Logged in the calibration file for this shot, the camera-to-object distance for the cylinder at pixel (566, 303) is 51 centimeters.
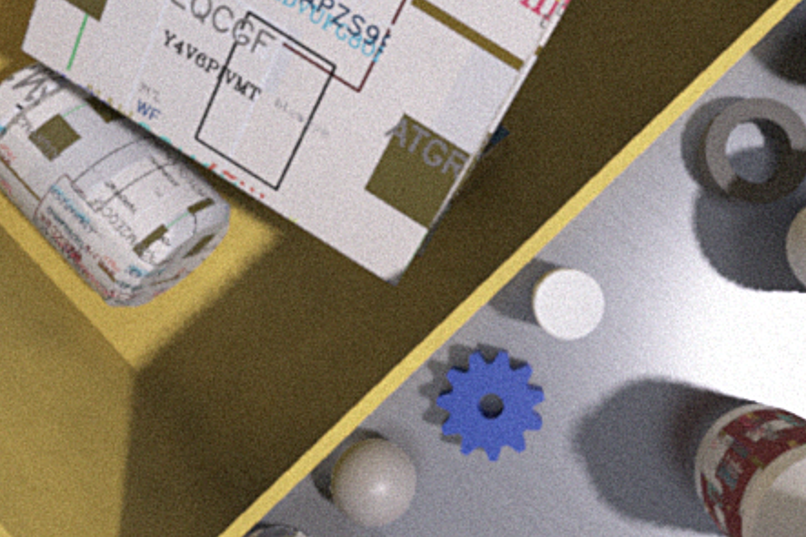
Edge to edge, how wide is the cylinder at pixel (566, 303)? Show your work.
Distance from the camera = 51.0 cm (your figure)
Edge pixels: (536, 288), (599, 319)
Span in pixels = sqrt((599 - 536)^2 + (319 - 288)^2) = 70 px
Focal length ≈ 920 px
Real span = distance from the camera * span in pixels / focal length = 51.0 * 70 / 920 = 3.9 cm
